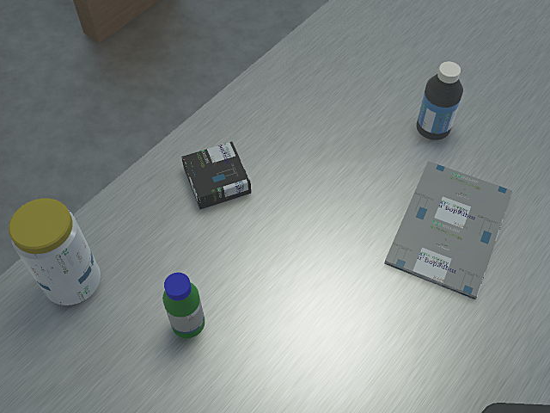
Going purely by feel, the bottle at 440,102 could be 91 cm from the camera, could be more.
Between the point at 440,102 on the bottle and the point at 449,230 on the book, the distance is 18.6 cm.
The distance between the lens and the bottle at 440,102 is 94.7 cm.
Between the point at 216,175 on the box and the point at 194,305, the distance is 23.1 cm.
